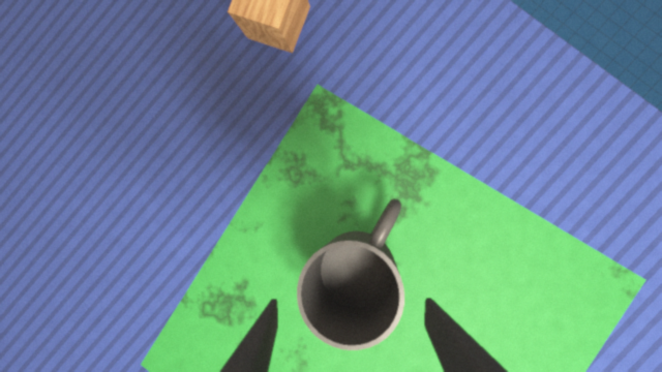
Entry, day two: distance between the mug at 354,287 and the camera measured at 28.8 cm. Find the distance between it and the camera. 28.8 cm.
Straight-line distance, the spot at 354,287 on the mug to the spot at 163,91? 24.3 cm.
